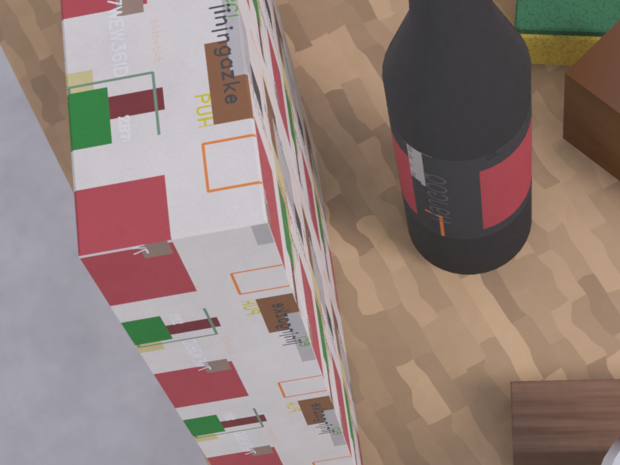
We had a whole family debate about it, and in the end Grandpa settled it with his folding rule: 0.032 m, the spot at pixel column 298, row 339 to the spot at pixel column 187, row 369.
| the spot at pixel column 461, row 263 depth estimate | 0.582 m |
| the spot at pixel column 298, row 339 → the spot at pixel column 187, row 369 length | 0.032 m |
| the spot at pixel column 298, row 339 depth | 0.405 m |
